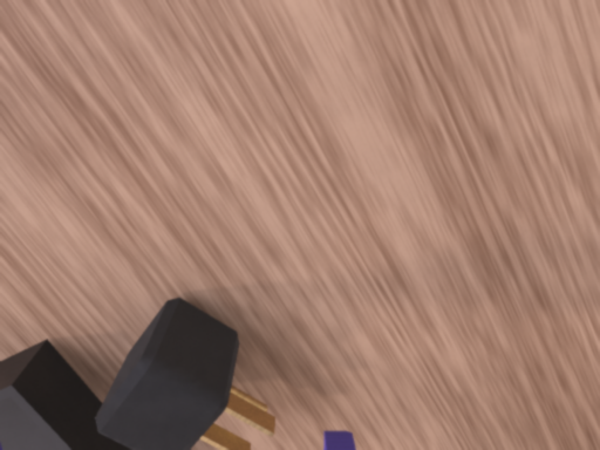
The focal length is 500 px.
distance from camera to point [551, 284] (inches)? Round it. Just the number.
6

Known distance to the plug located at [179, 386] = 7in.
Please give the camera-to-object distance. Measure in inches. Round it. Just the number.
7

